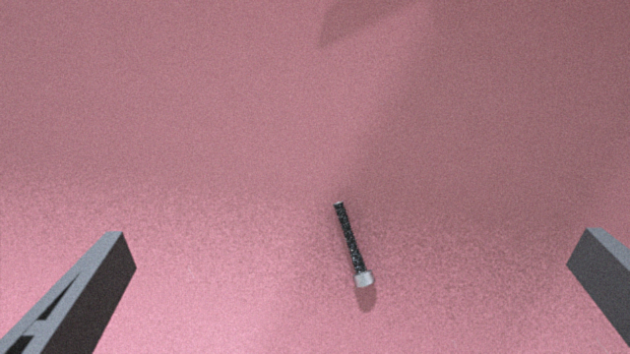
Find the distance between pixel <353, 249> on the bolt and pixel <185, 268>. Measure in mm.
About 85 mm.
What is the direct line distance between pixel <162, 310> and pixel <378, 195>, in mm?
About 120 mm.
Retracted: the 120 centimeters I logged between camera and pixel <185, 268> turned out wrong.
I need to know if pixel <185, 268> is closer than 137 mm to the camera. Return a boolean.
False
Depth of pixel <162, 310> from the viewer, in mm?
About 176 mm.
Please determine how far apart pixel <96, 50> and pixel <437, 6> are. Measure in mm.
About 185 mm.
